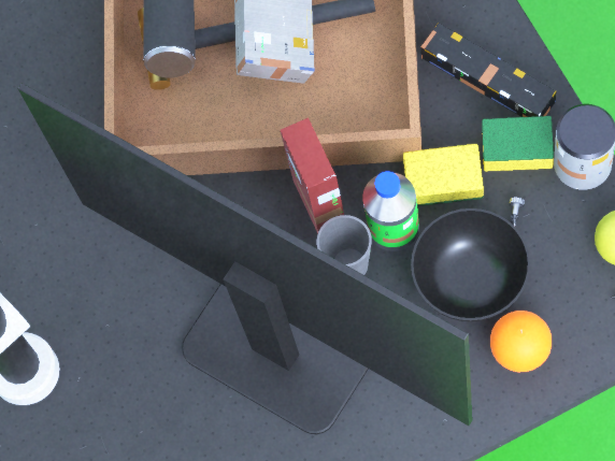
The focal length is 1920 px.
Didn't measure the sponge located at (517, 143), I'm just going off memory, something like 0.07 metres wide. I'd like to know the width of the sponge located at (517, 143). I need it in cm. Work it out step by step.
Distance: about 243.4 cm
Edges: (483, 145), (552, 142)
Apparent size = sqrt((552 - 483)^2 + (145 - 142)^2) = 69 px
Actual size = distance * apparent size / focal length = 243.4 * 69 / 1920 = 8.7 cm
